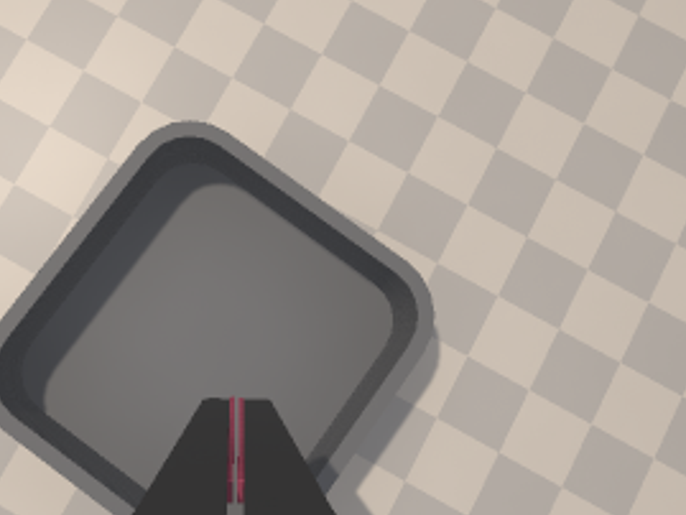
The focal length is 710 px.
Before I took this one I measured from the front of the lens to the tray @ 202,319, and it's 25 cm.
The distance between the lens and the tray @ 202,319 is 25 cm.
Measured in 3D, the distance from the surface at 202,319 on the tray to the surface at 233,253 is 3 cm.
